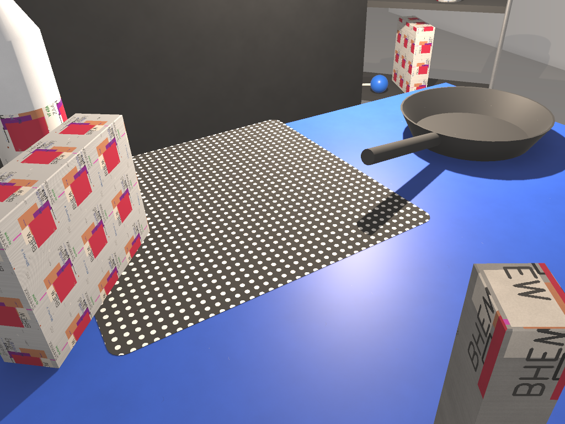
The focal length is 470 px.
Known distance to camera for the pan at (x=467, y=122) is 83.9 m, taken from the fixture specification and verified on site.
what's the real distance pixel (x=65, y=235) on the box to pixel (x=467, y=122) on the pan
Roughly 69.7 cm.
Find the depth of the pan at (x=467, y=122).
83.9 m can't be right. It looks like about 83.9 cm.
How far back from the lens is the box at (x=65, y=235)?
42.1 cm from the camera.
